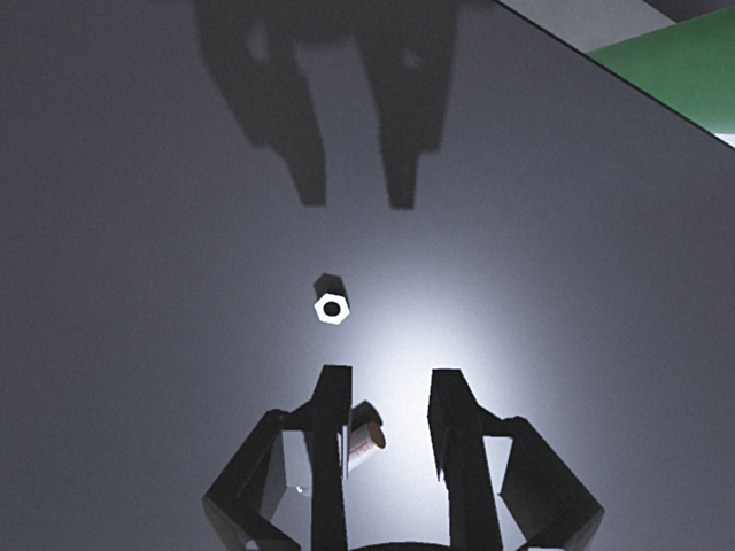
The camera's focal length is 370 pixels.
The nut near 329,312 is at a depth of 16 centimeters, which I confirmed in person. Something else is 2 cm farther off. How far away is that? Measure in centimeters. 18 cm.
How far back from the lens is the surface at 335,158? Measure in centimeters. 13.8 cm.
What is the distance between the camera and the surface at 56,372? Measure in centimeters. 18 cm.
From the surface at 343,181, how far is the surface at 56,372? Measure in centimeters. 17 cm.
